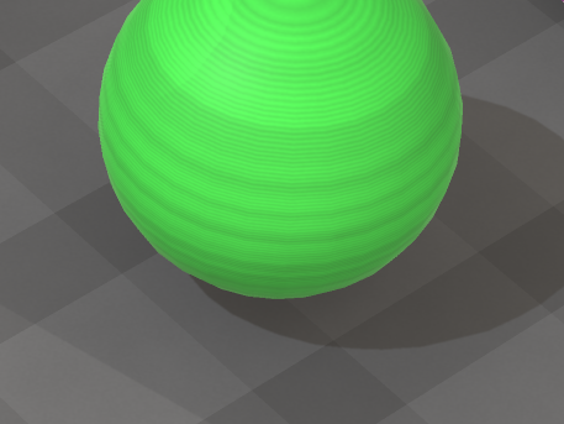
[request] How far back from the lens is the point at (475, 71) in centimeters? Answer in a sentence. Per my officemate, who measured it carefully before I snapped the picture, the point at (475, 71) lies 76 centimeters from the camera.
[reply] The camera is 76 centimeters from the point at (475, 71).
